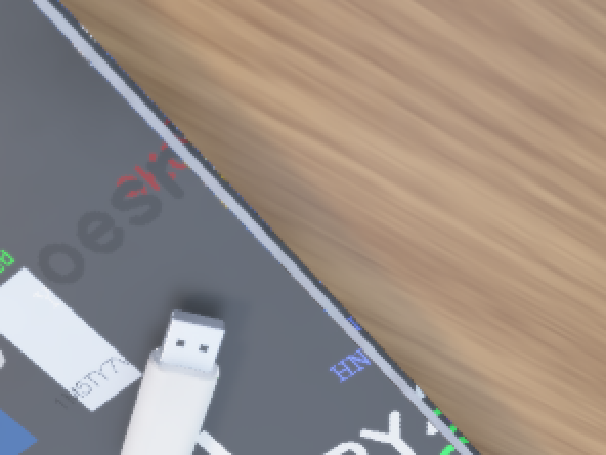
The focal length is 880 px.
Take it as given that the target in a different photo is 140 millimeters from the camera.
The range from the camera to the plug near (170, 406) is 199 millimeters.
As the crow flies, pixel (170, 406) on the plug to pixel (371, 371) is 48 millimeters.
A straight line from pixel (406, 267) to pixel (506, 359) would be 40 millimeters long.
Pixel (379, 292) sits 220 millimeters from the camera.
